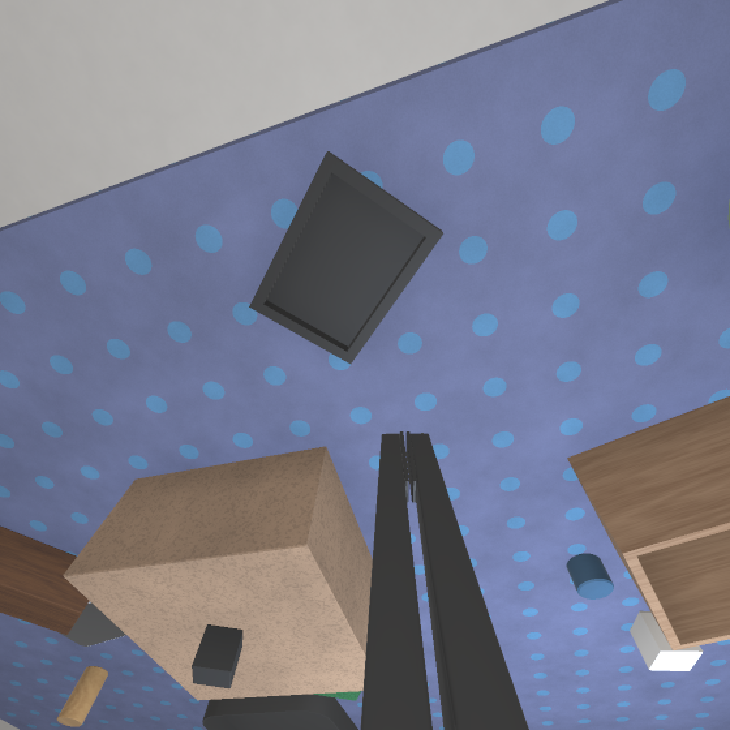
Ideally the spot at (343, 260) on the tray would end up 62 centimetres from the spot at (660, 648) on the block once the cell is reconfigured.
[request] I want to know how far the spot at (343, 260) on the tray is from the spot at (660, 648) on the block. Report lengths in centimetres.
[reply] It comes to 46.3 centimetres.
